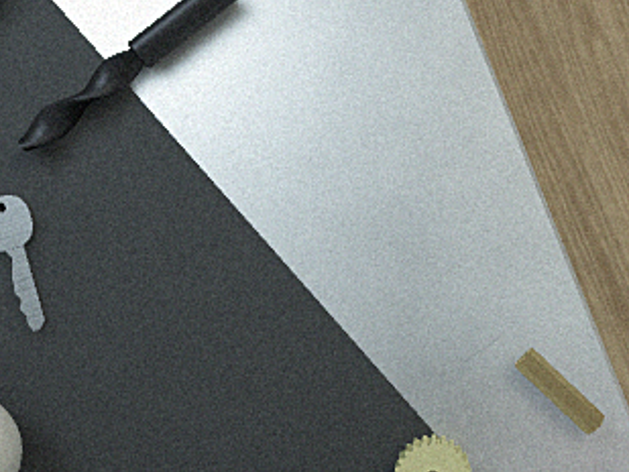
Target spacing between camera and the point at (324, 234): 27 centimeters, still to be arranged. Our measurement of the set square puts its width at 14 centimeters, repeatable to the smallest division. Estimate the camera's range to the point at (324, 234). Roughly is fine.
30 centimeters.
